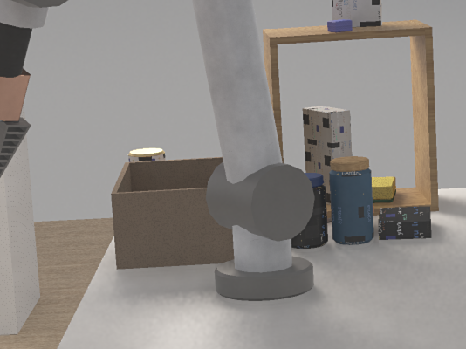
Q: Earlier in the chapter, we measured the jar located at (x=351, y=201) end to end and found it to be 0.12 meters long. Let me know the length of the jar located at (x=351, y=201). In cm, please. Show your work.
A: Actual size ≈ 12.0 cm (given)
There's nothing to calculate: the length is 12.0 cm.
